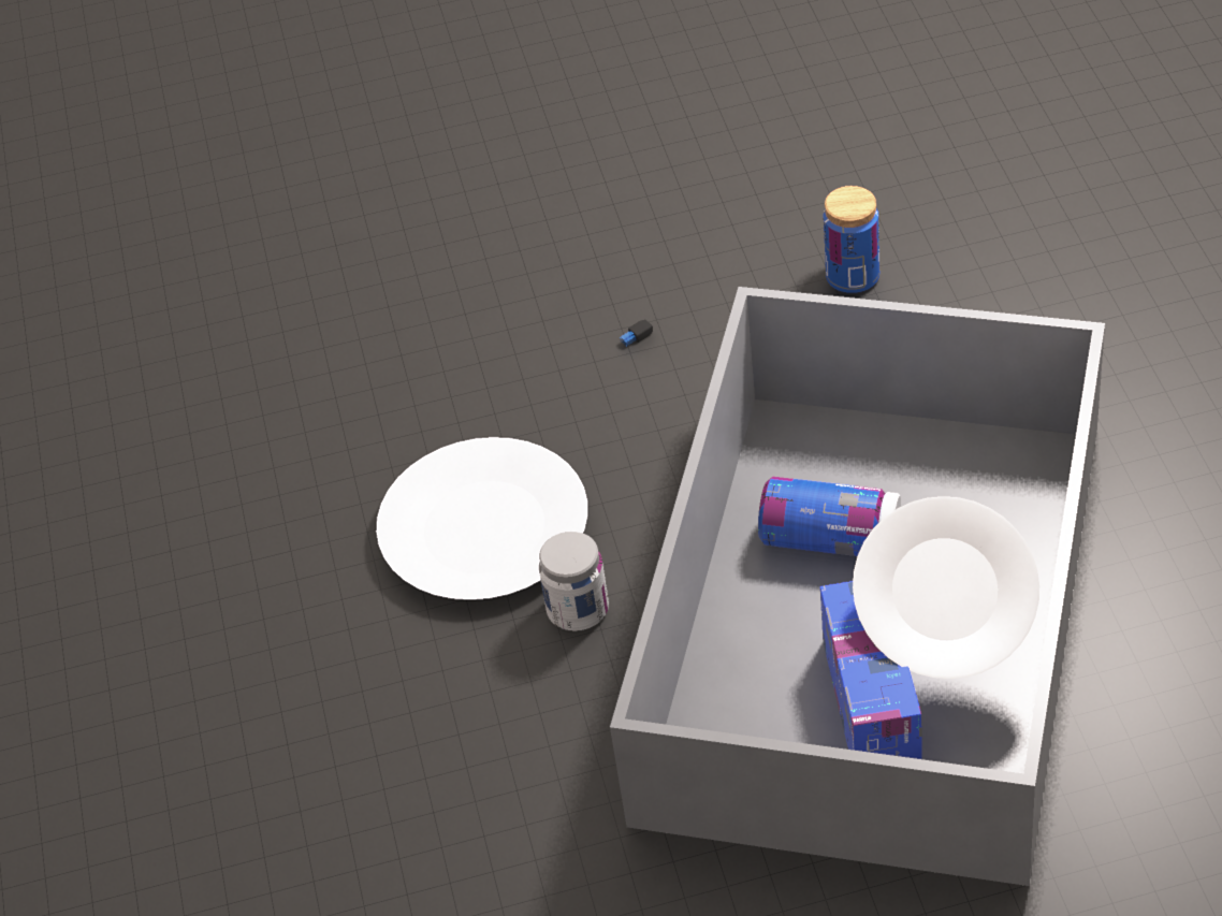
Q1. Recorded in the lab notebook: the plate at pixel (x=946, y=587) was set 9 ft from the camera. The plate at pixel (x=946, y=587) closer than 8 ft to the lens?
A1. Nope

